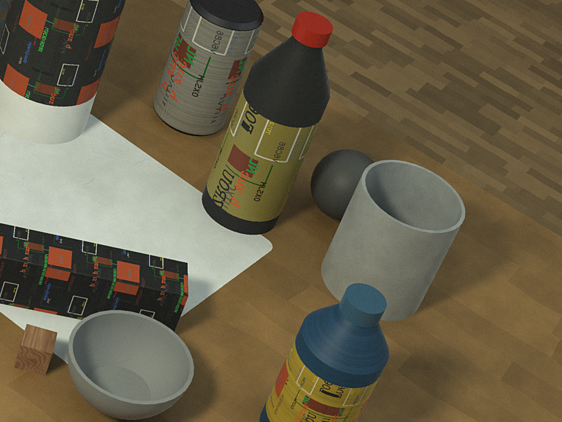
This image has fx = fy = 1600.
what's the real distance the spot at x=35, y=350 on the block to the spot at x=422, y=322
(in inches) approximately 13.8 inches
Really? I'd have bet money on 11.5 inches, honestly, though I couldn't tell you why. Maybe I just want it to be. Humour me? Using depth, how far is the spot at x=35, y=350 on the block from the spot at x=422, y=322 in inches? approximately 13.8 inches
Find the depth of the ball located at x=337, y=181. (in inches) approximately 52.8 inches
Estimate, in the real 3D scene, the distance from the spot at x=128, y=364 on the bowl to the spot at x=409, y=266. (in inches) approximately 9.7 inches
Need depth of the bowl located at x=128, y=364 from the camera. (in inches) approximately 45.3 inches
